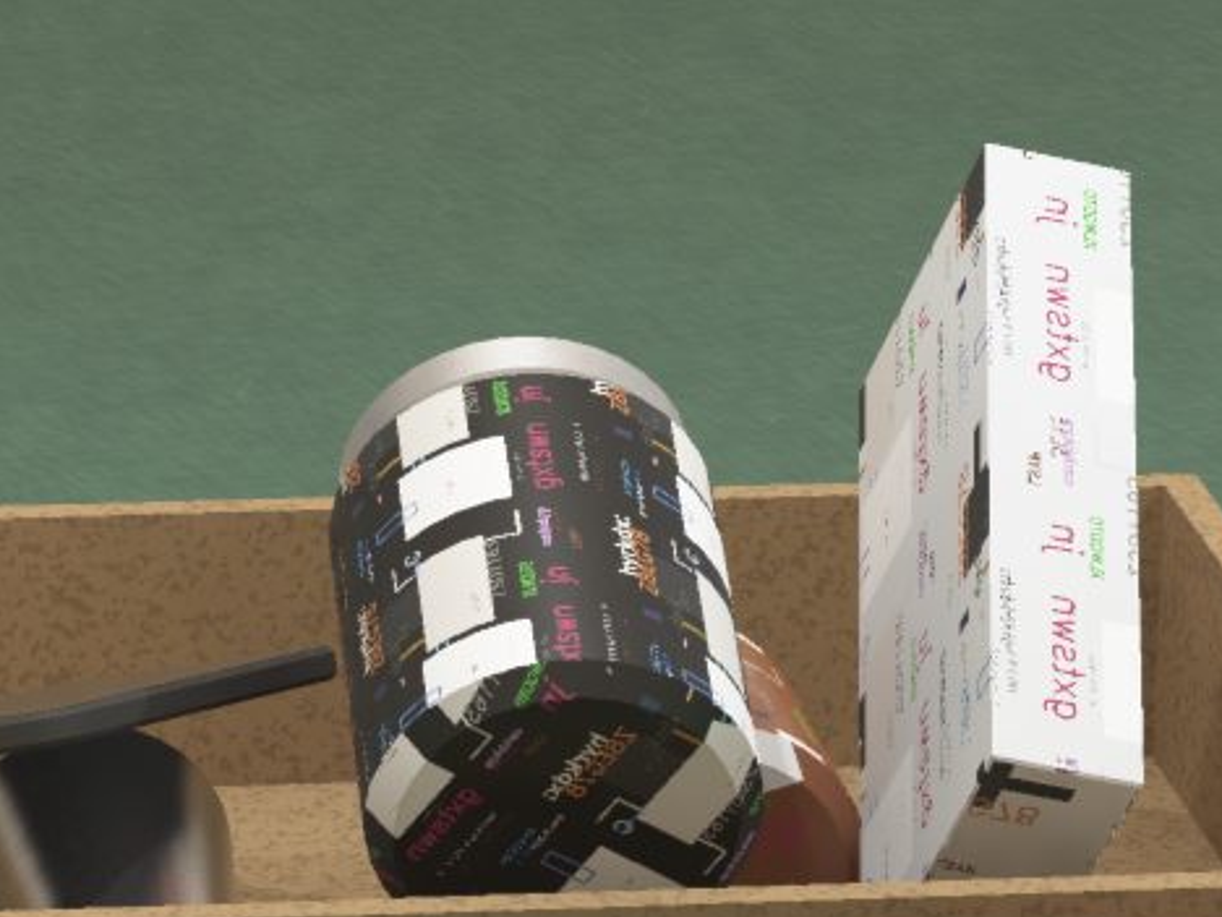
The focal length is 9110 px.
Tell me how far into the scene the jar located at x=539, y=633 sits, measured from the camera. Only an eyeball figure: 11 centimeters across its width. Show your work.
True span ≈ 8.7 cm
Opposite edges: (343, 645), (730, 598)
Span in pixels = √((730 - 343)² + (645 - 598)²) = 390 px
Distance from the camera = focal length × true span / span in pixels = 9110 × 8.7 / 390 = 203.2 cm
